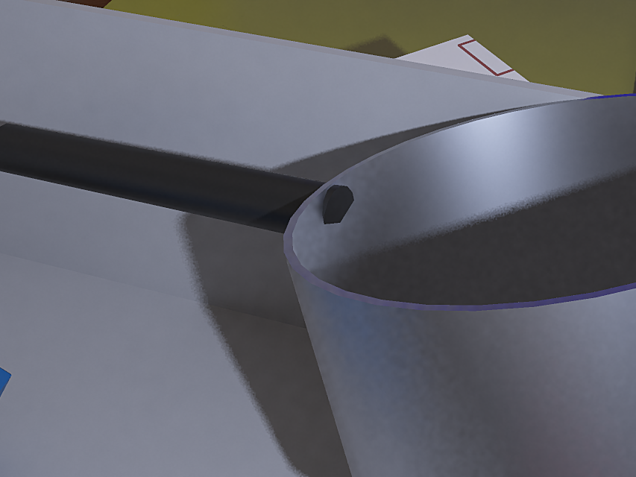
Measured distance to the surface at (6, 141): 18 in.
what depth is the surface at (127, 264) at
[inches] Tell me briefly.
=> The depth is 22.1 in.
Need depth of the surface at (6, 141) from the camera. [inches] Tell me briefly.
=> 18 in from the camera.
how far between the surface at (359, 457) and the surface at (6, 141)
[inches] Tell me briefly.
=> Straight line: 8.8 in.
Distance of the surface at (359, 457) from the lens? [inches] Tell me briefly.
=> 13 in from the camera.
